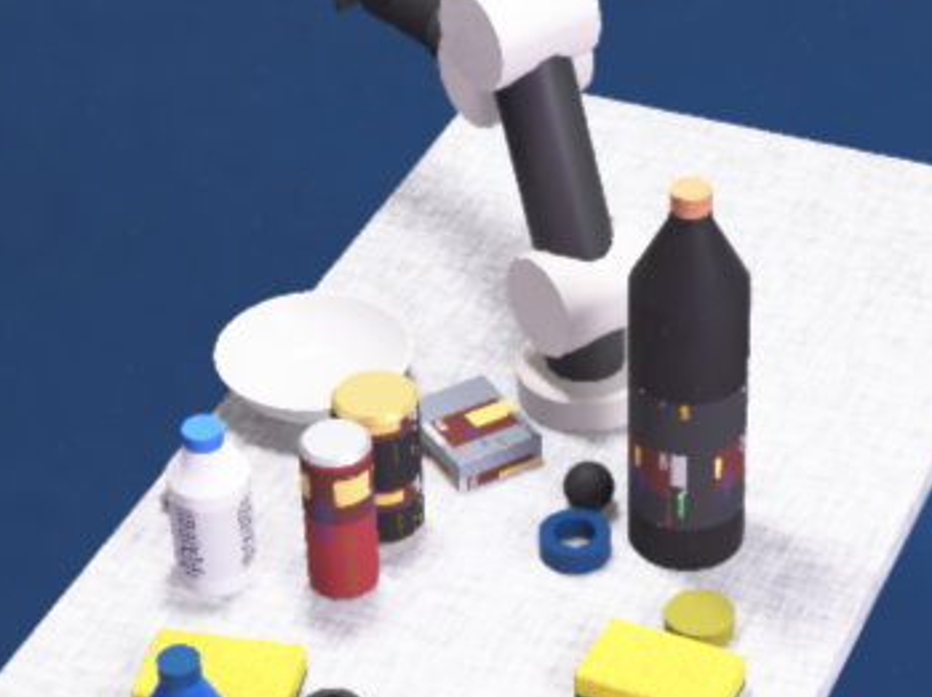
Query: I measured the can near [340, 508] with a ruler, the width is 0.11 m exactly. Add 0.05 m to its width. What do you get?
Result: 0.16 m
